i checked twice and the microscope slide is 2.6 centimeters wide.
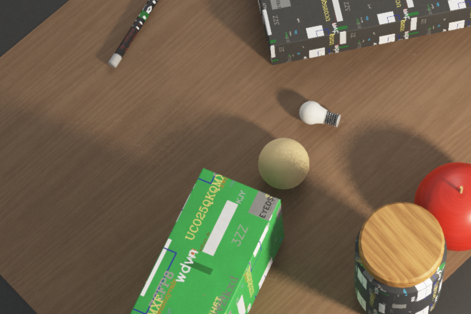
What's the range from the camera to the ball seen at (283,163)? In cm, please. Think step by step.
Real size ≈ 4.2 cm
Edges: (258, 163), (308, 163)
Apparent size = 308 - 258 = 50 px
Focal length ≈ 1680 px
Depth = focal length × real size / apparent size = 1680 × 4.2 / 50 = 141.1 cm
